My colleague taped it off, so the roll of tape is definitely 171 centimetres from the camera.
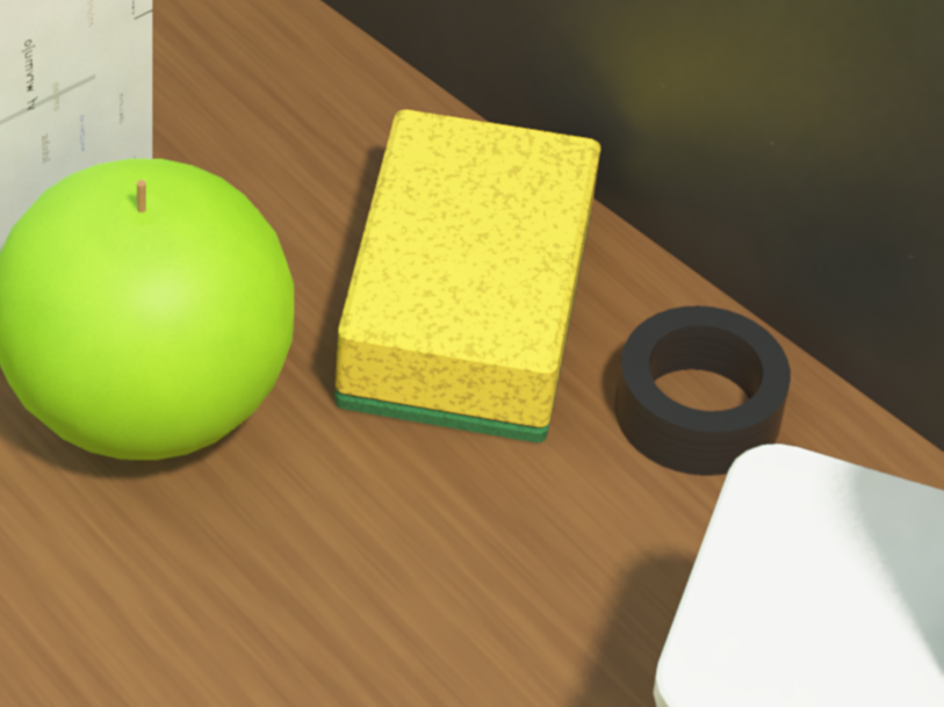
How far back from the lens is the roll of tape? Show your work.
Depth ~ 171.0 cm (given)
Answer: 171.0 cm
